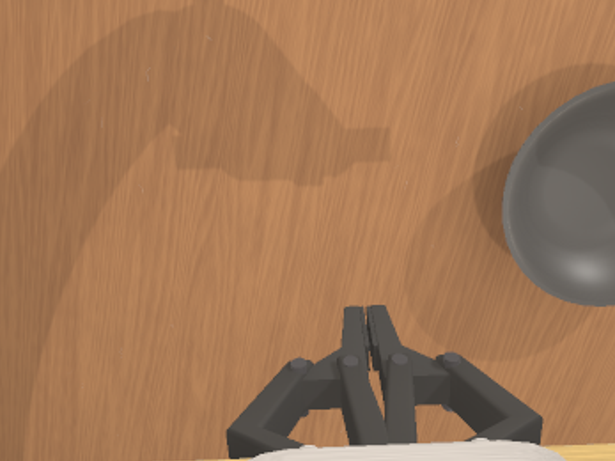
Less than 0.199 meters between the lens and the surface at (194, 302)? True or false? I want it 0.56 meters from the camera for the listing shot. False
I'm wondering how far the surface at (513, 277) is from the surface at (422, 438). 0.146 meters
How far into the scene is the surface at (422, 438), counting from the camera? 0.309 meters
